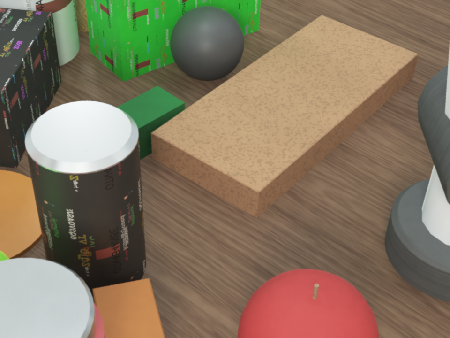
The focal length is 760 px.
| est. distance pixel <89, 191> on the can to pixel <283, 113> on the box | 233 mm |
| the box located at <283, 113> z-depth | 622 mm |
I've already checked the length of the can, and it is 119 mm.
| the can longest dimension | 119 mm |
